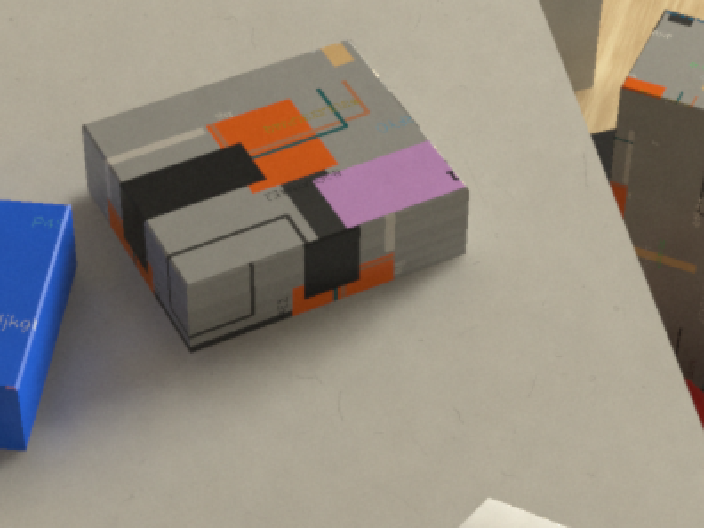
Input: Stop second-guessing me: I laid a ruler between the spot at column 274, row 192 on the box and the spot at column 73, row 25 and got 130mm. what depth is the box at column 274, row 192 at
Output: 644mm
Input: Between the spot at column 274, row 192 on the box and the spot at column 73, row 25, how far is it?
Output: 130mm
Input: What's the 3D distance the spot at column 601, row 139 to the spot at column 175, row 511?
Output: 563mm
